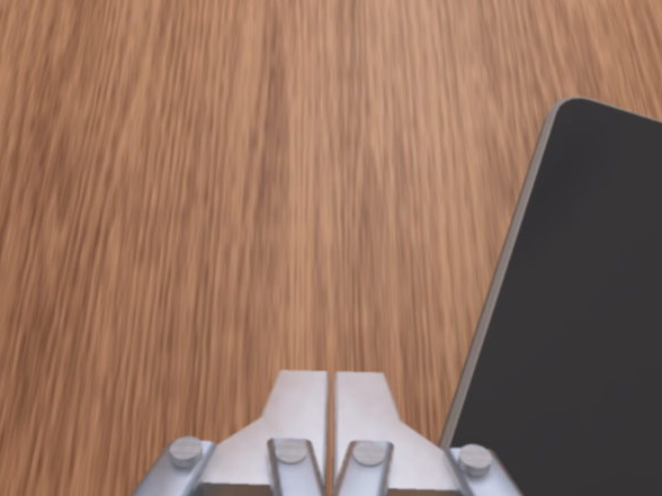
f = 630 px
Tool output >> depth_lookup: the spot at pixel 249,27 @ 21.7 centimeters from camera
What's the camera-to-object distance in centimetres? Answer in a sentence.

In camera coordinates, the spot at pixel 249,27 has a depth of 21.7 centimeters.

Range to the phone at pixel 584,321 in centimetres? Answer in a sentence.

The z-distance from the camera to the phone at pixel 584,321 is 17 centimeters.

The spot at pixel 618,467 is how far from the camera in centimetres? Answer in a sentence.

Along the camera's viewing axis, the spot at pixel 618,467 is 15.6 centimeters out.

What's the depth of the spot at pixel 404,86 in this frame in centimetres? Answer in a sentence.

The range from the camera to the spot at pixel 404,86 is 20.8 centimeters.

